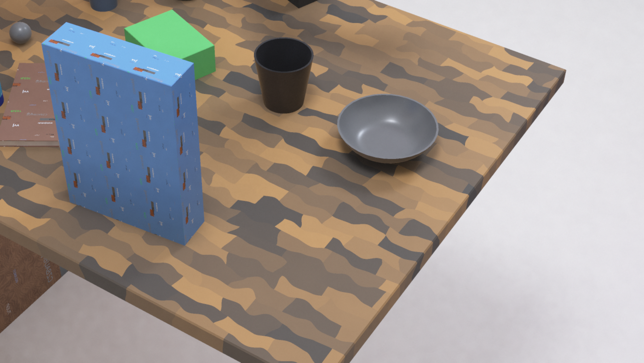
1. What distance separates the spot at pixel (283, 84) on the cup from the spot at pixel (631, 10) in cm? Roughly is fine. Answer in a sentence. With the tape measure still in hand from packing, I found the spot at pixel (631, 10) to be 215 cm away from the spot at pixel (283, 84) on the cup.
As the crow flies, the spot at pixel (283, 84) on the cup to the spot at pixel (631, 10) is 215 cm.
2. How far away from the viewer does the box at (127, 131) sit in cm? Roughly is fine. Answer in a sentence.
Relative to the camera, the box at (127, 131) sits at a depth of 138 cm.
